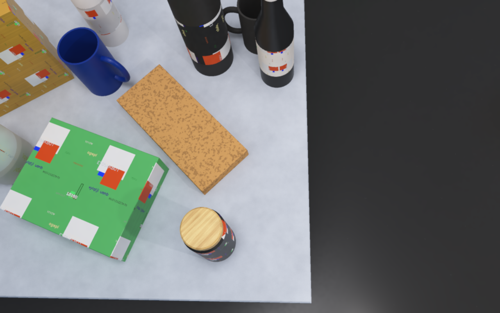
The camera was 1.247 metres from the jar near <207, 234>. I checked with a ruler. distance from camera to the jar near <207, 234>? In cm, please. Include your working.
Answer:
Distance from the camera = 124.7 cm (given)
No estimate is needed, so the answer is 124.7 cm.
